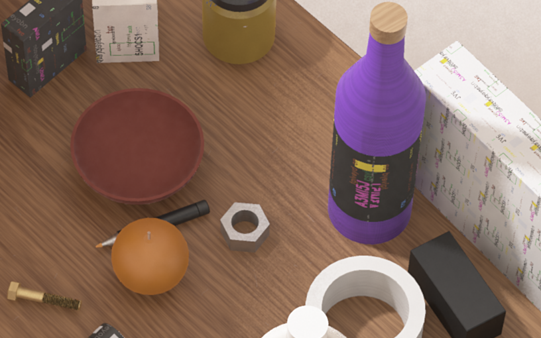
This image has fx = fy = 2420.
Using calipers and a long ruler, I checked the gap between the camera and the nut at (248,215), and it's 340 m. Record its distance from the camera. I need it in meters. It looks closer to 2.18 m, so I'd double-check that 340 m.
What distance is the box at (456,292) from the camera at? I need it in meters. 2.1 m or so.
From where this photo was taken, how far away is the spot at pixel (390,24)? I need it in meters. It's roughly 1.94 m from the lens.
